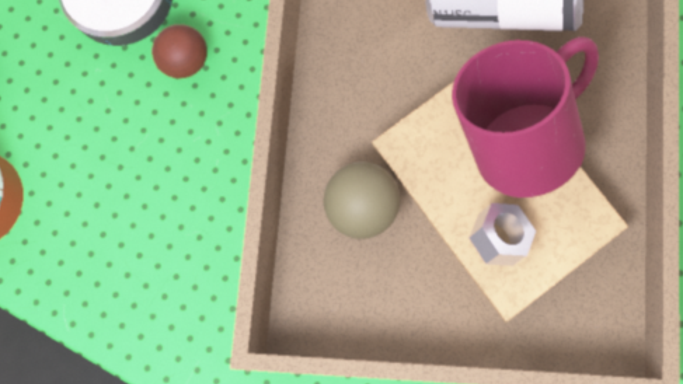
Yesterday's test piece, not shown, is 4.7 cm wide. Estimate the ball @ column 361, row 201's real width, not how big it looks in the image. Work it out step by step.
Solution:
Depth ≈ 76.6 cm
Edges: (334, 227), (388, 174)
Size in the image = sqrt((388 - 334)^2 + (227 - 174)^2) = 76 px
Focal length ≈ 1060 px
Real size = depth * size in the image / focal length = 76.6 * 76 / 1060 = 5.5 cm
